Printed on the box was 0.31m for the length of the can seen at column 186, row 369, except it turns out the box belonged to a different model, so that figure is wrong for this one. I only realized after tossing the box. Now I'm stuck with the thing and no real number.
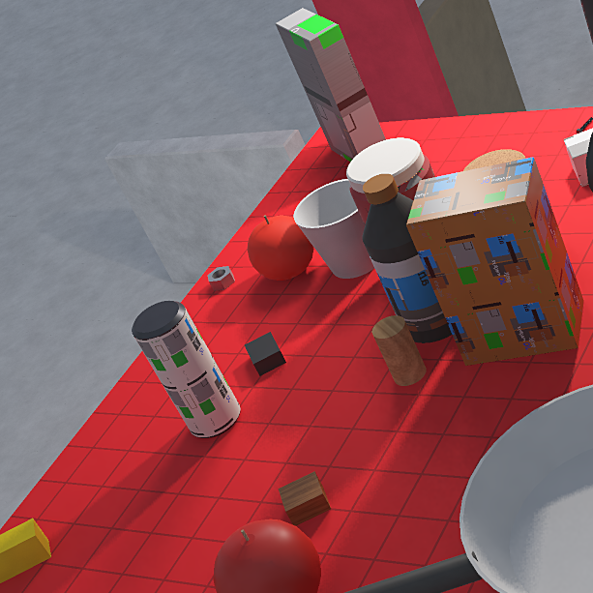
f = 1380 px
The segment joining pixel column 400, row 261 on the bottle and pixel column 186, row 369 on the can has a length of 0.22m.
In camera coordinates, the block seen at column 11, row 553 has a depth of 1.24m.
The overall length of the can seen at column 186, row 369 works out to 0.14m.
